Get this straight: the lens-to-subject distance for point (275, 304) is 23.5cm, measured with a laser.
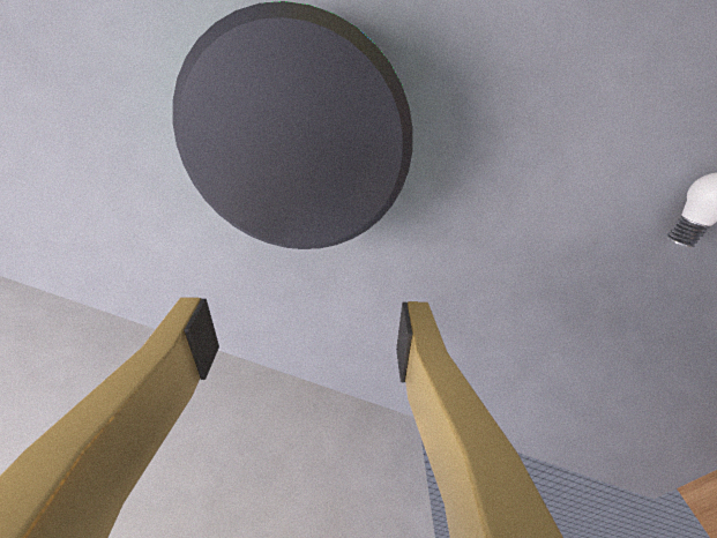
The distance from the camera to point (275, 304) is 23.5cm.
